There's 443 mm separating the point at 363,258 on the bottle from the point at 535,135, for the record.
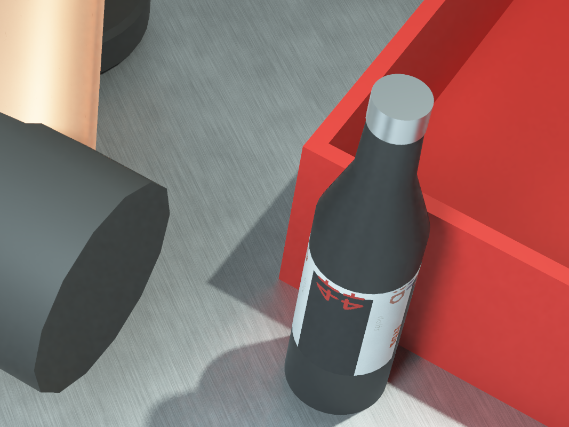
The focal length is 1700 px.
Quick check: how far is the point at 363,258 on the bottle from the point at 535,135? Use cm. 44.3
